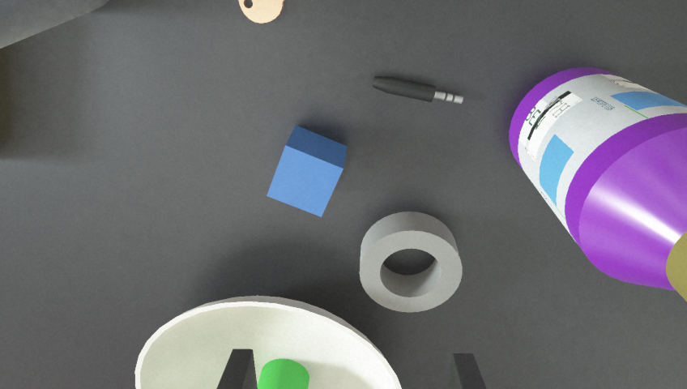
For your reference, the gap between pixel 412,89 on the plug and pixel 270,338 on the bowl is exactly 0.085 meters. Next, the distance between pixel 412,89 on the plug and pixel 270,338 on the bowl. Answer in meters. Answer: 0.085 meters
